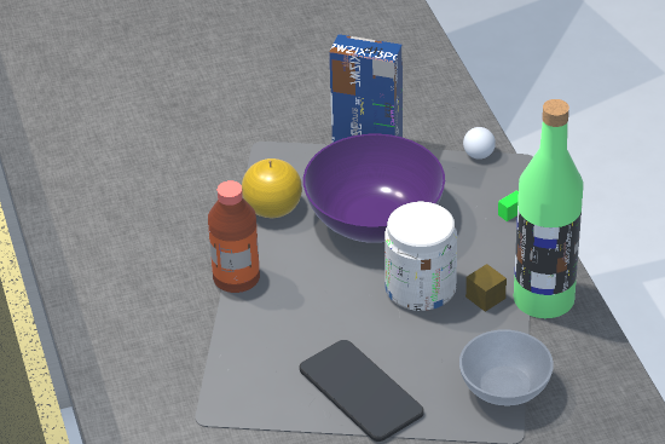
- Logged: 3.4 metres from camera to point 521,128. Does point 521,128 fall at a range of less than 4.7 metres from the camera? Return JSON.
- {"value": true}
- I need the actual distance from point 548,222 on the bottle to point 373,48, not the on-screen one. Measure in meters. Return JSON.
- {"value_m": 0.3}
